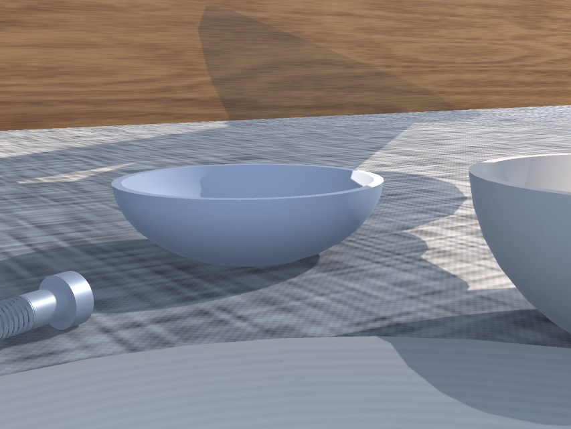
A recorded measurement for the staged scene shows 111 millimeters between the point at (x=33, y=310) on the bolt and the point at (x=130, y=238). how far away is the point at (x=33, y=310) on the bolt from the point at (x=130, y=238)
111 millimeters
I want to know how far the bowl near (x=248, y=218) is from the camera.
218 millimeters
